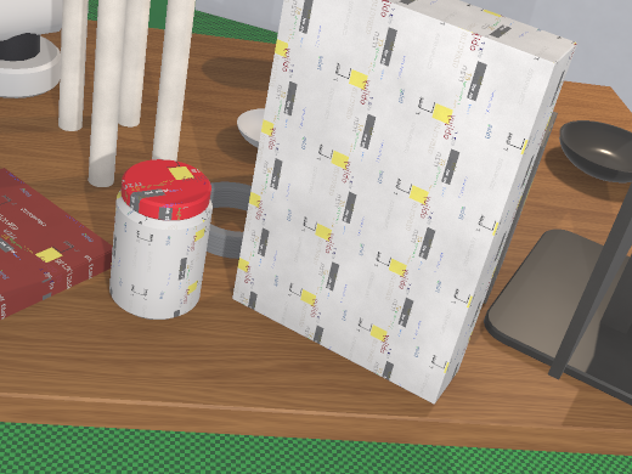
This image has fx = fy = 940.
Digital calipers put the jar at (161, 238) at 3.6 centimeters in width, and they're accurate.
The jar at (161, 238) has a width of 3.6 centimeters.
